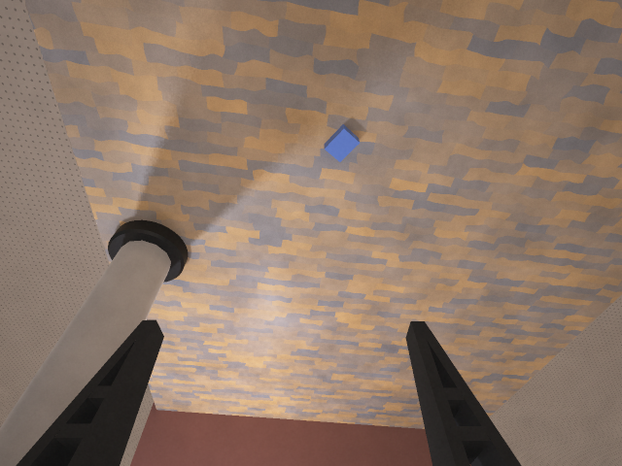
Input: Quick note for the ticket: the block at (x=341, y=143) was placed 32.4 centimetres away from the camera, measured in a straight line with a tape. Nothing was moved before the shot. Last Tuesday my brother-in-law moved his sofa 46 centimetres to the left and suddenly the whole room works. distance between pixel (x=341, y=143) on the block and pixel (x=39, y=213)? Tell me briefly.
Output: Straight line: 154.2 centimetres.
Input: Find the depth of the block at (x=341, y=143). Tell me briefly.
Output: The camera is 32.4 centimetres from the block at (x=341, y=143).
